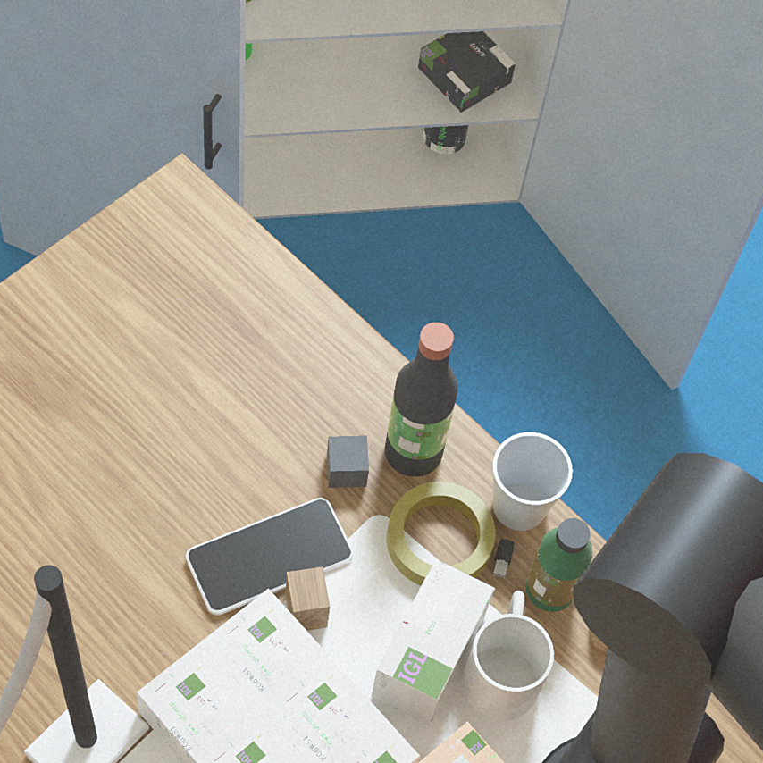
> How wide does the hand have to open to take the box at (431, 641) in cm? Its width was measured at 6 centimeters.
6 centimeters
